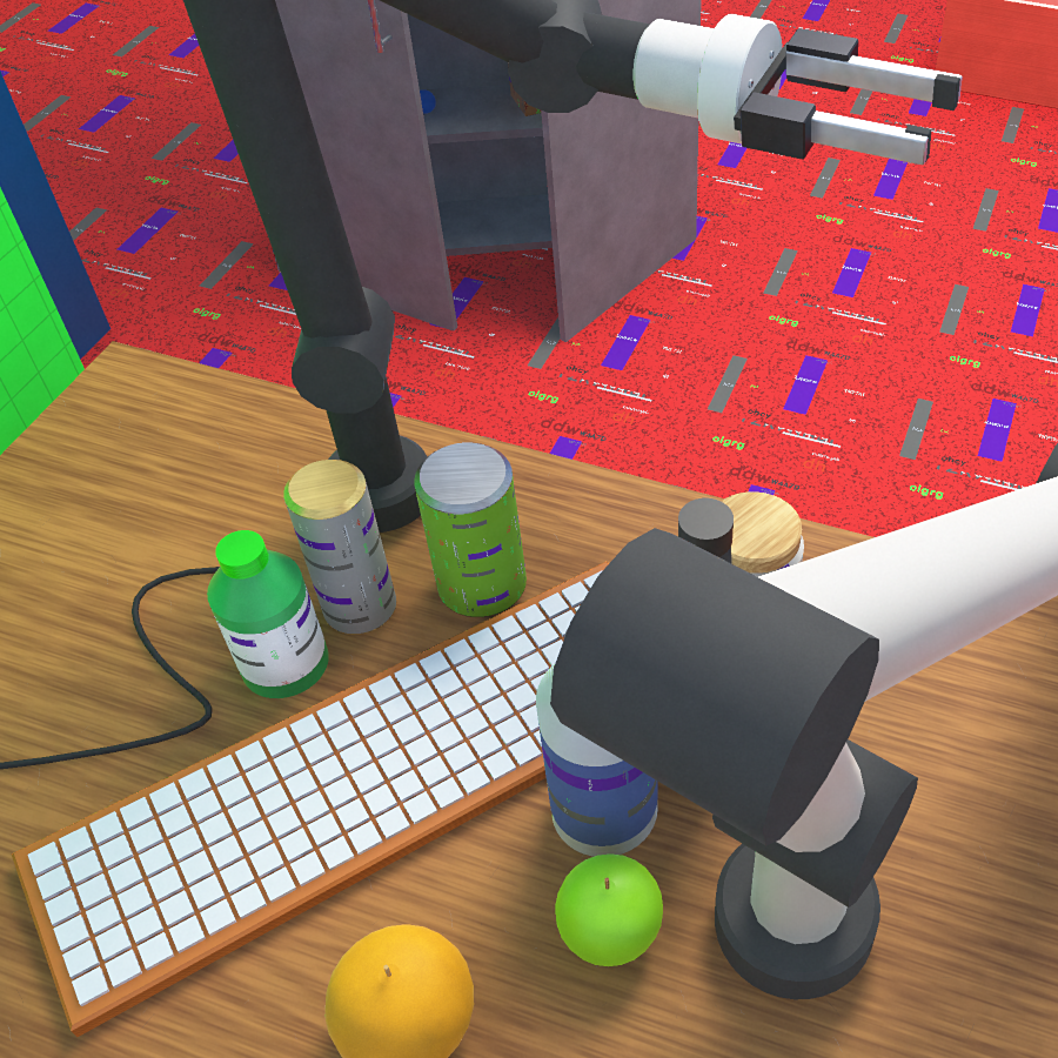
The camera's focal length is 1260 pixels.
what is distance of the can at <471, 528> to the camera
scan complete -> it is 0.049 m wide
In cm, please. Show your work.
Real span = 4.9 cm (as stated)
Edges: (425, 536), (518, 523)
Span in pixels = sqrt((518 - 425)^2 + (536 - 523)^2) = 94 px
Distance from the camera = focal length * real span / span in pixels = 1260 * 4.9 / 94 = 65.7 cm
